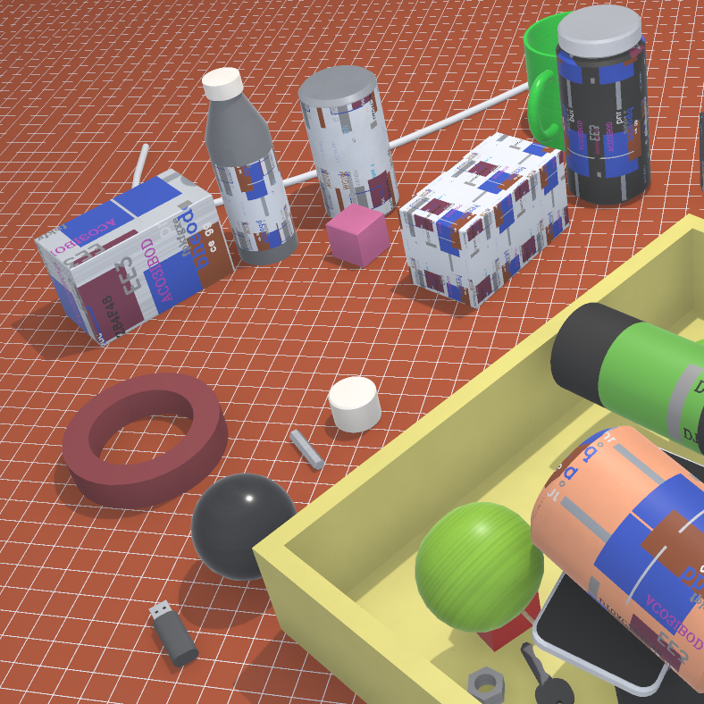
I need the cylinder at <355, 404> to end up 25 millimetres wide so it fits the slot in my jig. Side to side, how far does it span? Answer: 33 millimetres
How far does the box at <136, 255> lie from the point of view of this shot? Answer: 980 millimetres
